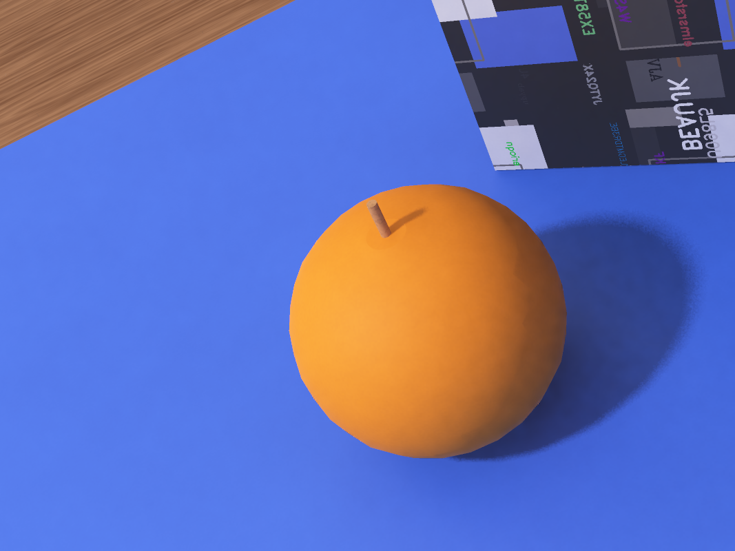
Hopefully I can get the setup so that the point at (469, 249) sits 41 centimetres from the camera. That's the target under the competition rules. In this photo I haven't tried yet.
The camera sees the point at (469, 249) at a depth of 29 centimetres.
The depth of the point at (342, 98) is 45 centimetres.
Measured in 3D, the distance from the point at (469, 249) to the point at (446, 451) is 5 centimetres.
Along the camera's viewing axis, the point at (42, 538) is 36 centimetres out.
